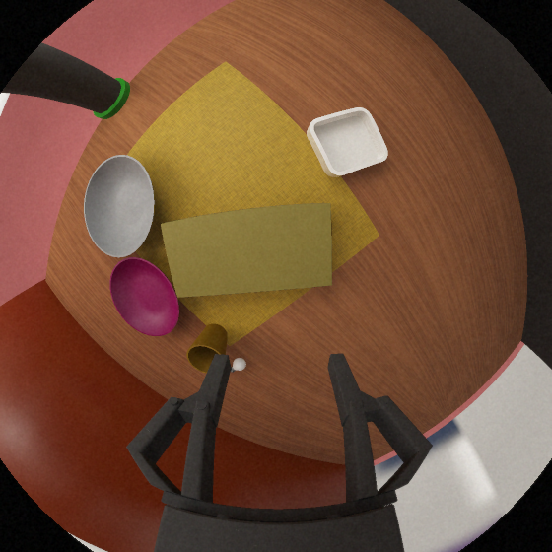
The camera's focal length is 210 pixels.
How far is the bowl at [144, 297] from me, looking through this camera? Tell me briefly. I'd estimate 344 mm.
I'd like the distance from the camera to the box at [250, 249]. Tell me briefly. That's 277 mm.
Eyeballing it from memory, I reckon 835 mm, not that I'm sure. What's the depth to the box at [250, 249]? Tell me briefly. I'd estimate 277 mm.
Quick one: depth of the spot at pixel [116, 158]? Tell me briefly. 216 mm.
